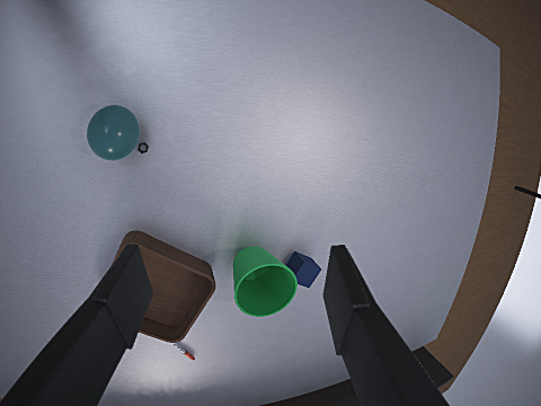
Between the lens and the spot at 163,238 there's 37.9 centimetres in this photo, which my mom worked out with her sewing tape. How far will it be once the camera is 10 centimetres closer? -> That would be 27.9 centimetres.
